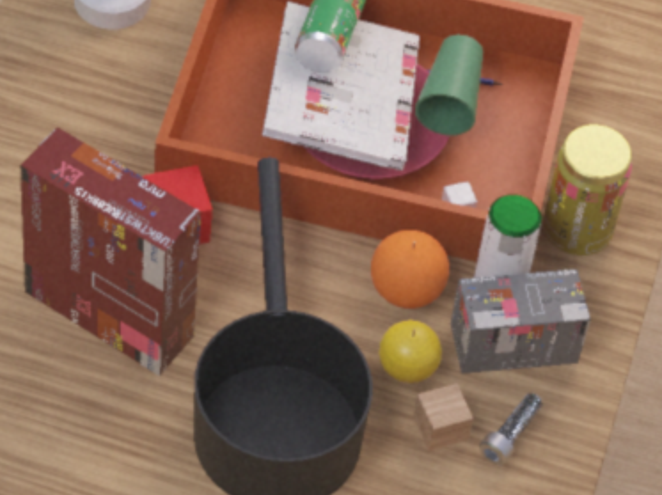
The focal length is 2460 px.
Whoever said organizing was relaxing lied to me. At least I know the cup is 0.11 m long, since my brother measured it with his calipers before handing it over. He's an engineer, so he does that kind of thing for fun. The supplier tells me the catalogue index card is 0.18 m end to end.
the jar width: 0.07 m
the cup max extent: 0.11 m
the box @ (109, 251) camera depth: 2.41 m
